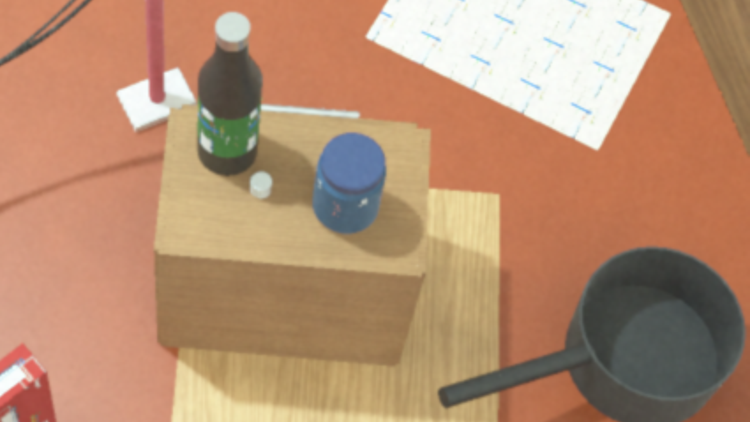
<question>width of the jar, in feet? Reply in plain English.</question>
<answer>In reality, the jar is 0.2 ft wide.</answer>
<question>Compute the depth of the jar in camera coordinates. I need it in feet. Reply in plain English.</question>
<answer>The distance between the lens and the jar is 5.4 ft.</answer>
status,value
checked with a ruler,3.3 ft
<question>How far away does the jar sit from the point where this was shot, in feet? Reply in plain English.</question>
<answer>Measured from the camera, the jar is 3.3 ft away.</answer>
